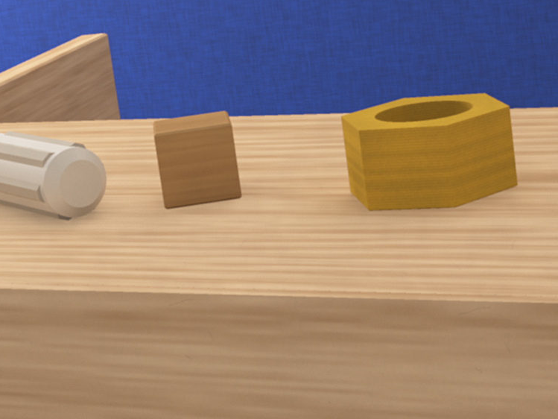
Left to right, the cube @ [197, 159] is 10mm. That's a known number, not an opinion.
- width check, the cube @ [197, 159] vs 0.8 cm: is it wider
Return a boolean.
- True
